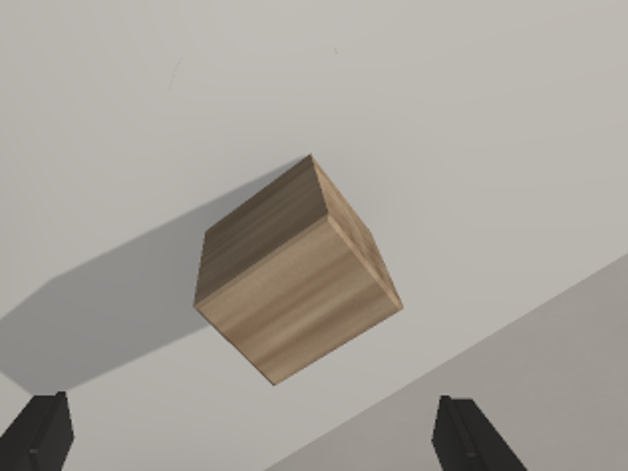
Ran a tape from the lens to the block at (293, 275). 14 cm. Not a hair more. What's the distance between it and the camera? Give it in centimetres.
No need to estimate: it's 14 centimeters.
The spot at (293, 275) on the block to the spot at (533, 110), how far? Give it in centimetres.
9.5 centimeters
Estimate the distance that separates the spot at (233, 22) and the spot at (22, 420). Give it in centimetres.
I get 11.7 centimeters.
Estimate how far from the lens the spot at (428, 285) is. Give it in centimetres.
That's 20.4 centimeters.
